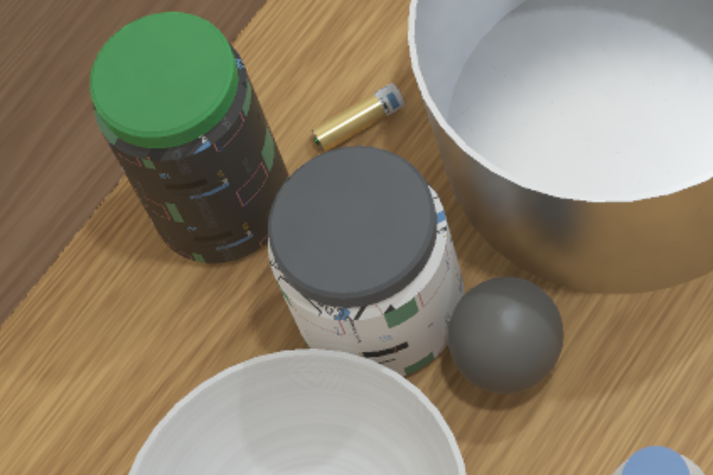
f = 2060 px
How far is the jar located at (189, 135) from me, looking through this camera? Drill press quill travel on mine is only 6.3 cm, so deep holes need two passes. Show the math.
True size ≈ 7.0 cm
Opposite edges: (123, 171), (259, 103)
Size in pixels = √((259 − 123)² + (171 − 103)²) = 152 px
Distance from the camera = focal length × true size / size in pixels = 2060 × 7.0 / 152 = 94.9 cm
